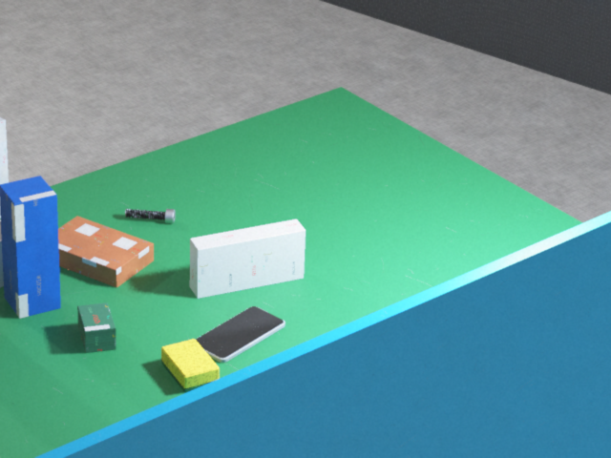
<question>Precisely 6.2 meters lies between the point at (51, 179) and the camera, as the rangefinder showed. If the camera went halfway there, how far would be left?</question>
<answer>3.1 meters</answer>
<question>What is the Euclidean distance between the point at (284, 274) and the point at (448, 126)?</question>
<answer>approximately 2.54 meters</answer>
